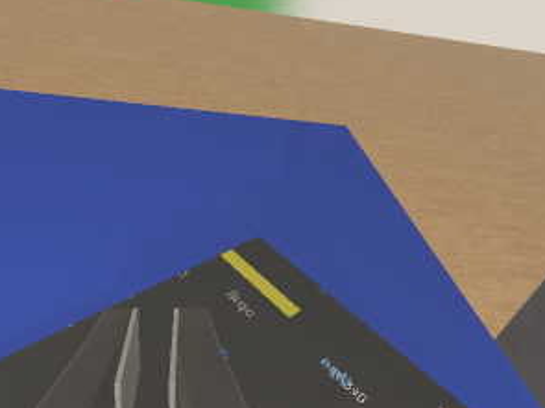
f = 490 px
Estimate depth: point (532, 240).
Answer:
224.4 centimeters.
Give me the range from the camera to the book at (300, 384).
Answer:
18.2 centimeters.
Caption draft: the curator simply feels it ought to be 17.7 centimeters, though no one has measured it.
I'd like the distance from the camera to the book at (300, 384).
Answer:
18.2 centimeters.
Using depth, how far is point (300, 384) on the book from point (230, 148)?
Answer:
18.3 centimeters.
